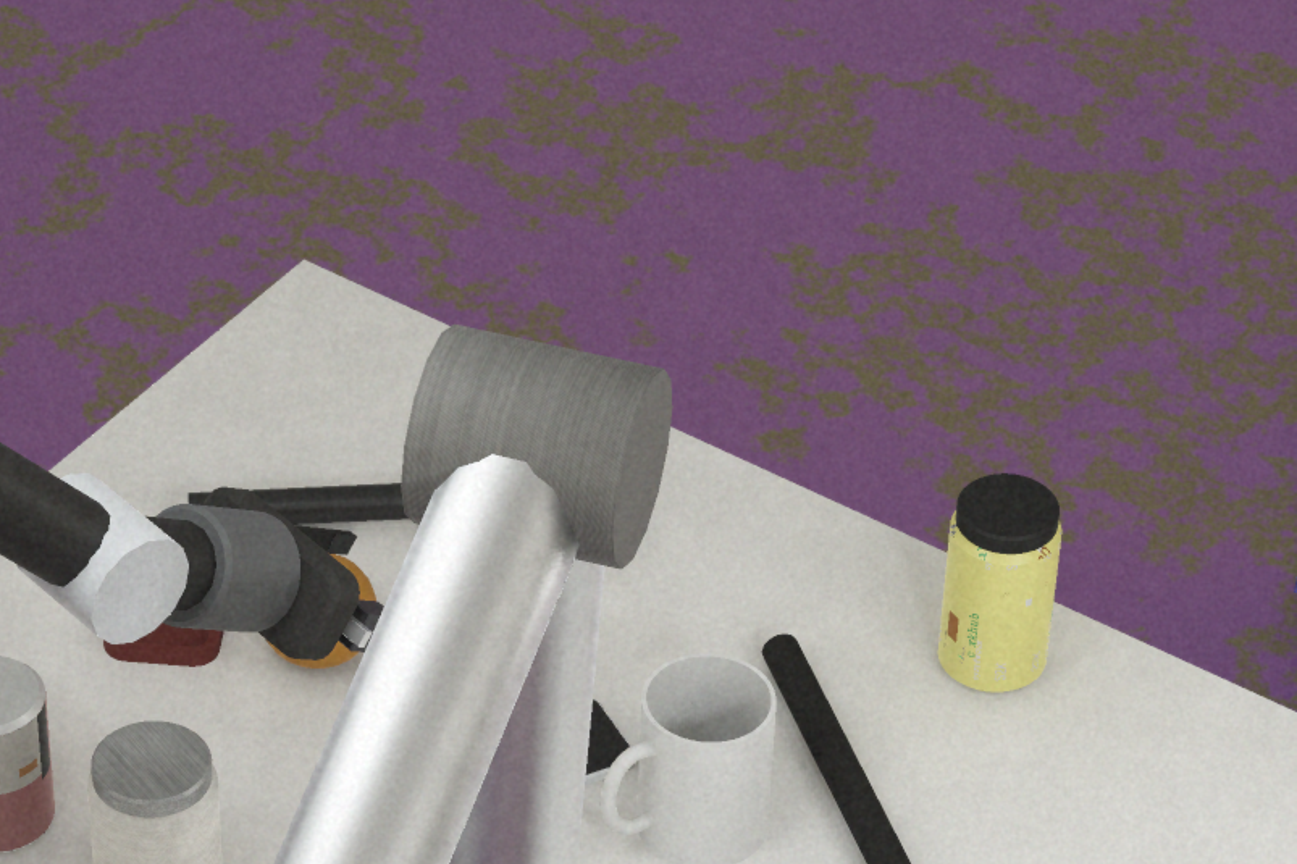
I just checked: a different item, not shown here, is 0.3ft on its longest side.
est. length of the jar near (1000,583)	0.5ft
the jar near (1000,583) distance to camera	10ft
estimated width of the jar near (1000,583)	0.2ft
